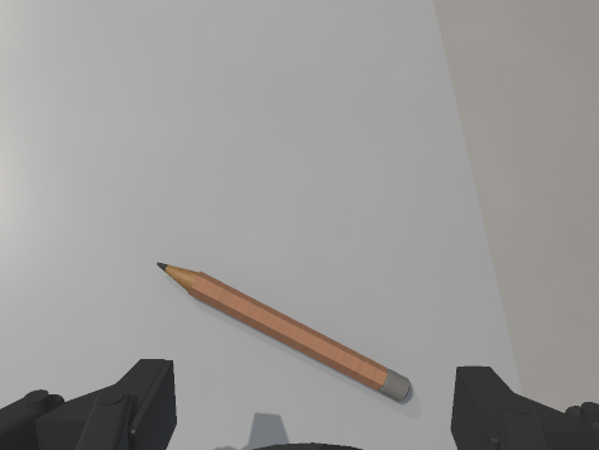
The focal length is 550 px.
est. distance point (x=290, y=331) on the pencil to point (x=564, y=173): 14.9 centimetres
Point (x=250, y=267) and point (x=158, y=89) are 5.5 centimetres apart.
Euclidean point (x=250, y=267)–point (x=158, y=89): 5.5 centimetres
